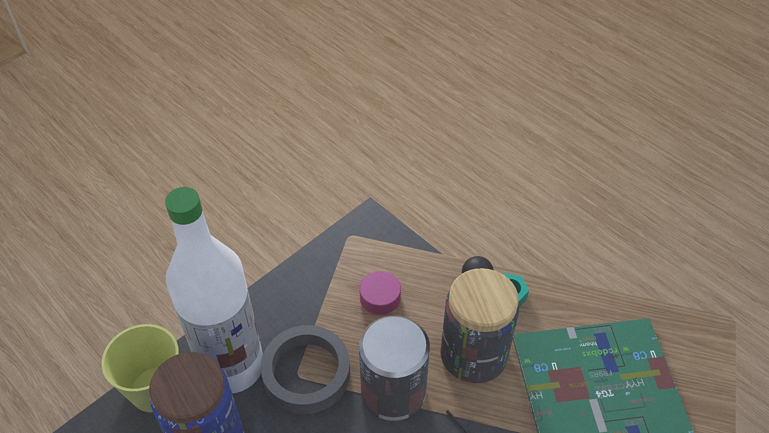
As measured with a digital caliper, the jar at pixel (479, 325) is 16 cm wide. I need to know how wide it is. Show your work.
Real span = 16.0 cm, as given
So the width is 16.0 cm.
